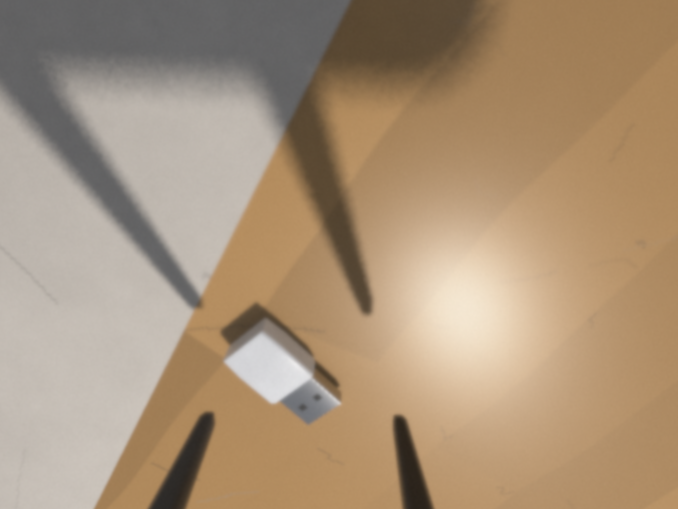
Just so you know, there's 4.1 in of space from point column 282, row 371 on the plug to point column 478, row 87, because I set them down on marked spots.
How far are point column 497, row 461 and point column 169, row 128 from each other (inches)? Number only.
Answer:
6.6
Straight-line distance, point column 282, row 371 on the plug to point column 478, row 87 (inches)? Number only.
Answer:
4.1
